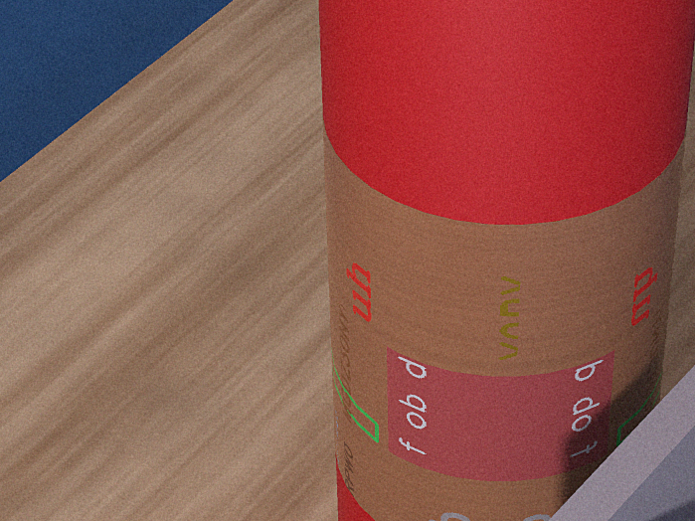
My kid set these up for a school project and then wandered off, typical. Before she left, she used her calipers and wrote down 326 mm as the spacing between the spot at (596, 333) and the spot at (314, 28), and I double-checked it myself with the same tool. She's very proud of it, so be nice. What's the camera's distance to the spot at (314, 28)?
825 mm
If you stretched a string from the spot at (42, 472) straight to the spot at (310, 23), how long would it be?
244 mm
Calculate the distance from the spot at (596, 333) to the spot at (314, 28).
326 mm
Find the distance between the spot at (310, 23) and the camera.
828 mm
